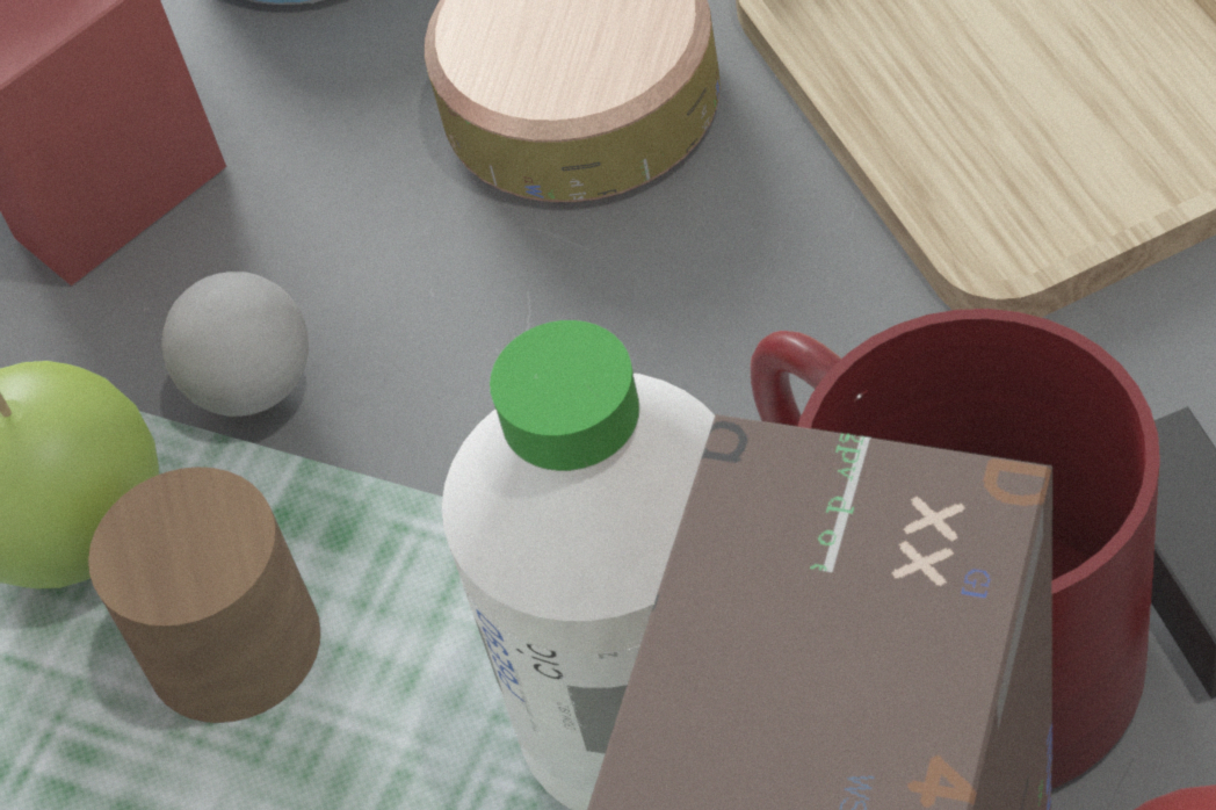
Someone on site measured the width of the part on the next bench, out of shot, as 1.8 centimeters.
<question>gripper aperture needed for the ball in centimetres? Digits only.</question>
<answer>3.9</answer>
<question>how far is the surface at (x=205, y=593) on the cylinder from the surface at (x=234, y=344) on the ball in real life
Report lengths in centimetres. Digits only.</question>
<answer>8.9</answer>
